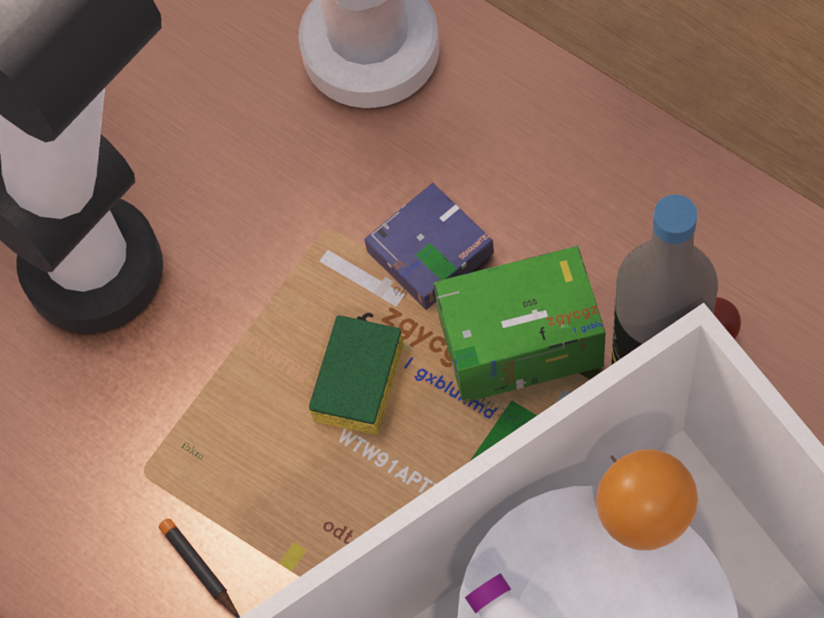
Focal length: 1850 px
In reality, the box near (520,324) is 13 centimeters wide.
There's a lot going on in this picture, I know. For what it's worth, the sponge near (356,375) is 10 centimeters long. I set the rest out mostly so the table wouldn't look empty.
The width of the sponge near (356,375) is 7 centimeters.
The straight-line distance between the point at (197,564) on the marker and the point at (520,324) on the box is 35 centimeters.
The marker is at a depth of 162 centimeters.
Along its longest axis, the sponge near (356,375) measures 10 centimeters.
